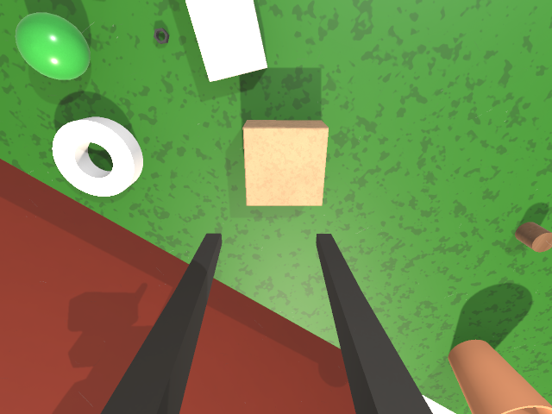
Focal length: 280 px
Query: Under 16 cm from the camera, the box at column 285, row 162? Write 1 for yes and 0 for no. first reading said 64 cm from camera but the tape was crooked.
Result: 0
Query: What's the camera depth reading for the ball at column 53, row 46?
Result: Estimated at 18.9 cm.
